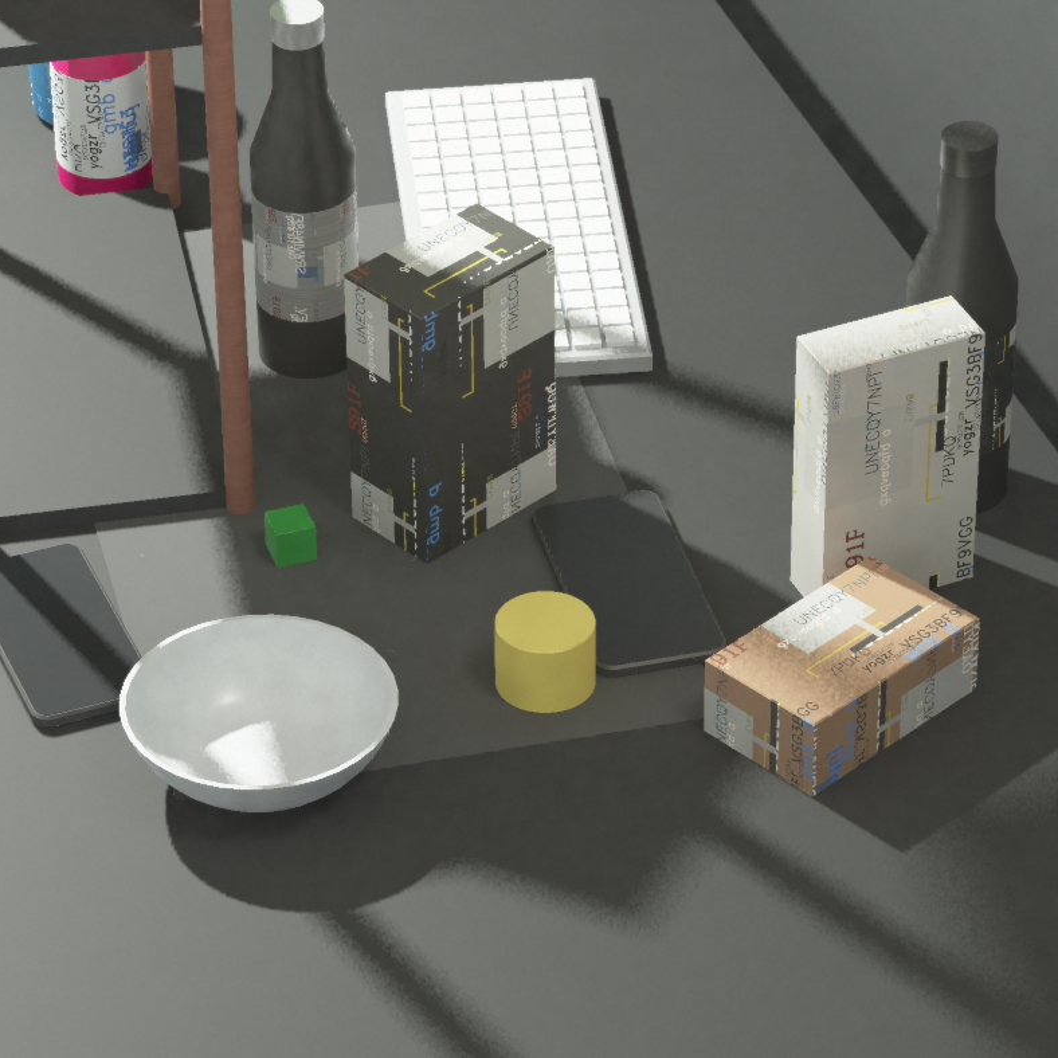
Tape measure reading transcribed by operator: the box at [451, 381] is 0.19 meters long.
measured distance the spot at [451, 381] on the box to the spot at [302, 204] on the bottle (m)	0.19
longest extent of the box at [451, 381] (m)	0.19
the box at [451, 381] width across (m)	0.12
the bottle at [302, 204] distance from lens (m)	3.16
